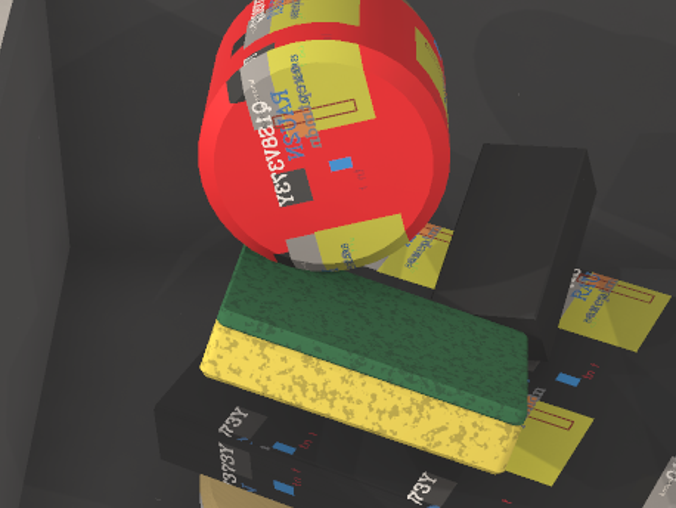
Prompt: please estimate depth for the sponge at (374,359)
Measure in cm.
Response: About 70.9 cm.

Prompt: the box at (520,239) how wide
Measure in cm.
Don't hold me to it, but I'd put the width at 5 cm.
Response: About 4.7 cm.

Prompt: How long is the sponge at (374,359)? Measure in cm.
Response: About 10.8 cm.

